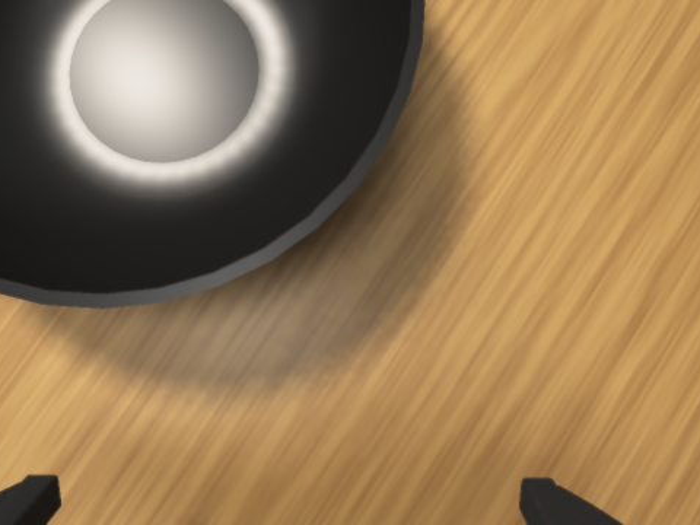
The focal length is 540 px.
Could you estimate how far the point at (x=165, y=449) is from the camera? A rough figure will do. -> 14 centimetres
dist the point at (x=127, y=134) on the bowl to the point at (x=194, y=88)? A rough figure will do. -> 2 centimetres
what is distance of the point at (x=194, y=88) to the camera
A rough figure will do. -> 15 centimetres
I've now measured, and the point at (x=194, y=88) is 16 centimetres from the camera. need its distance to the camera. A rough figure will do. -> 16 centimetres
